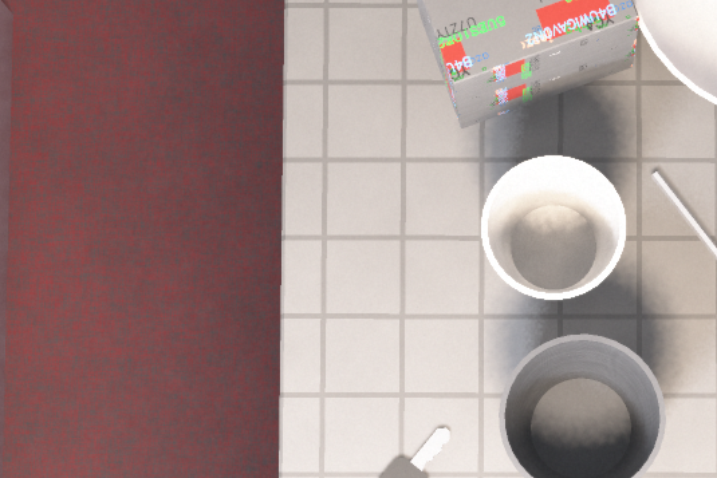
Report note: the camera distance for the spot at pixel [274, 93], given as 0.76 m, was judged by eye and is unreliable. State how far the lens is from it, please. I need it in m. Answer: 2.85
